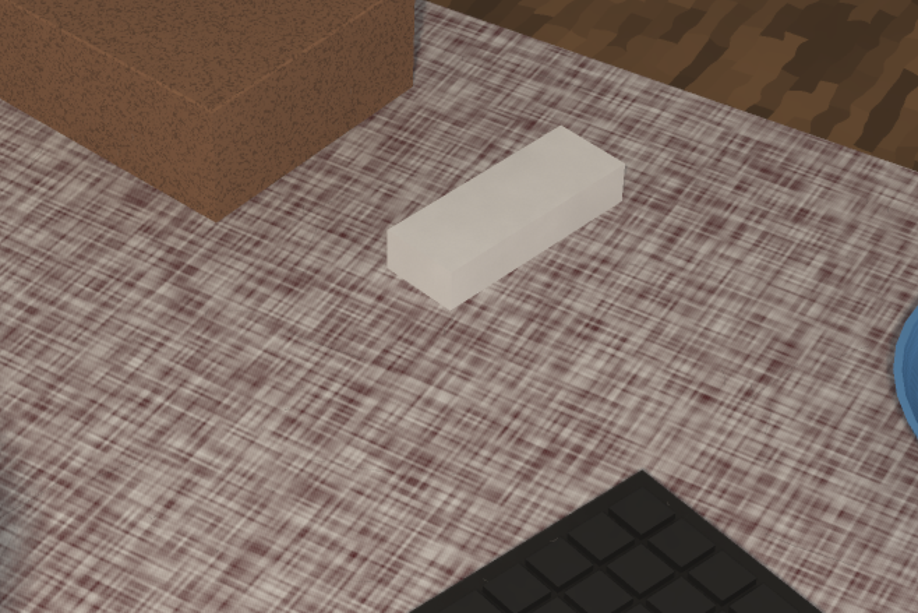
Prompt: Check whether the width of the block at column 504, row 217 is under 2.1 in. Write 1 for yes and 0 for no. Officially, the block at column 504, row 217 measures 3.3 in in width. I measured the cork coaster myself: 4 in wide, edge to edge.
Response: 0

